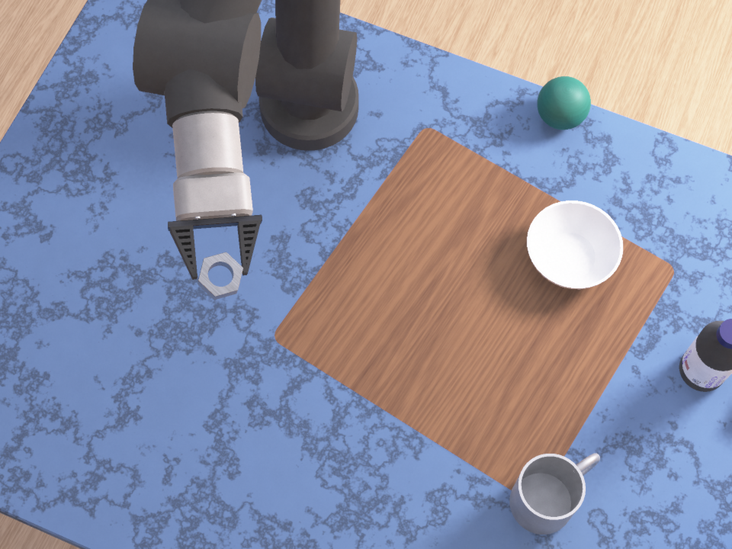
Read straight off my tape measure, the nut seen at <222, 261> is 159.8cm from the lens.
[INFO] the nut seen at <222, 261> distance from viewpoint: 159.8cm
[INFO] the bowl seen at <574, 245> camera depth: 204.6cm
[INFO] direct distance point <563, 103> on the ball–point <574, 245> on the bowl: 23.6cm
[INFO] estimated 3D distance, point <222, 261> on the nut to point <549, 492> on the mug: 64.4cm
